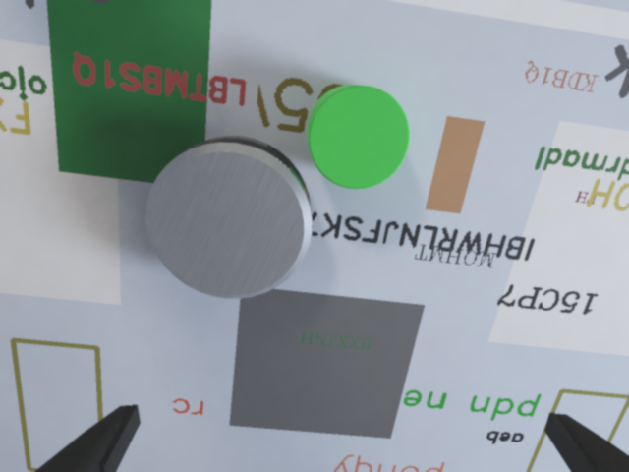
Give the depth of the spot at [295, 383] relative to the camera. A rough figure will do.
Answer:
29 cm
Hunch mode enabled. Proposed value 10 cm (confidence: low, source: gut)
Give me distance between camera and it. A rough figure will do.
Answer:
29 cm
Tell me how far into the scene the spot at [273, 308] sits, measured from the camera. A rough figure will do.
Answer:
27 cm
